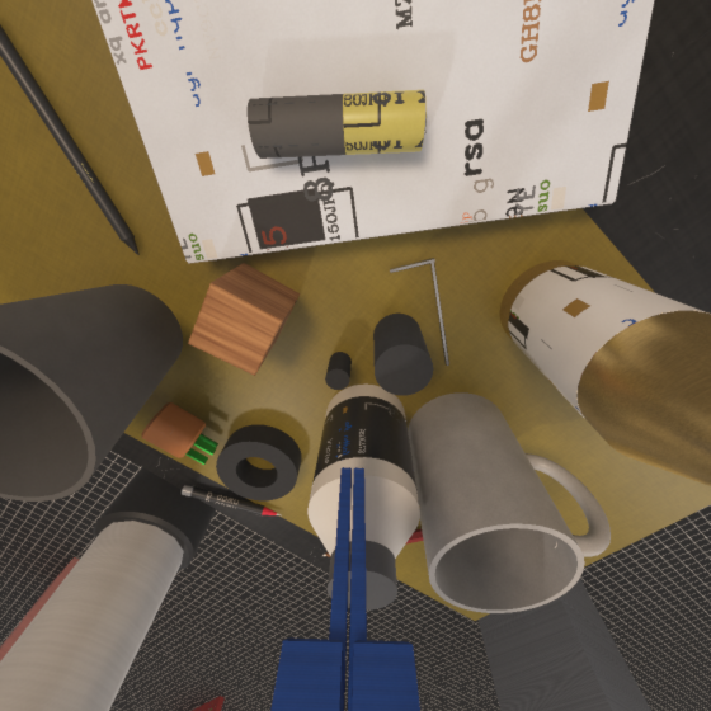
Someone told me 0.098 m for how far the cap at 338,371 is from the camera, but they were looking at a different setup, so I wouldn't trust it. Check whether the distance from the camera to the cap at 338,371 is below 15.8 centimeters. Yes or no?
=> no
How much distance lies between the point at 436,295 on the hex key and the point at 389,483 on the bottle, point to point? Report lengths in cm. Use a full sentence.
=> Measured point to point, the point at 436,295 on the hex key and the point at 389,483 on the bottle are 11.1 centimeters apart.
